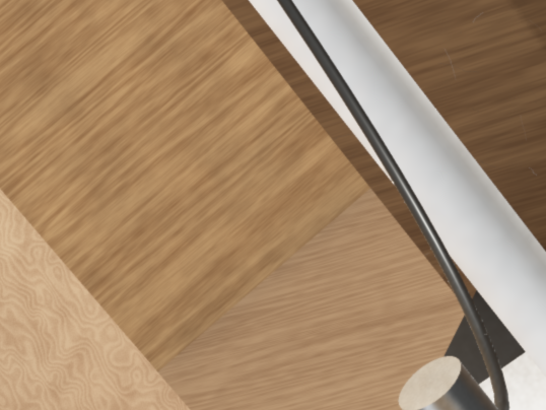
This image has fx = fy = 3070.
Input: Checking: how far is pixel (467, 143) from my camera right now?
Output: 108.8 centimetres.
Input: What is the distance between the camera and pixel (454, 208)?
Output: 95 centimetres.
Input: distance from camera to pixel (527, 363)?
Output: 104.1 centimetres.
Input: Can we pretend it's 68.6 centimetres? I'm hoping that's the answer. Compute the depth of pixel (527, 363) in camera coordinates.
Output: 104.1 centimetres.
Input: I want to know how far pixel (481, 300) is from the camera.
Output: 112.7 centimetres.
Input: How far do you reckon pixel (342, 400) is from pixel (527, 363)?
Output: 182.2 centimetres.
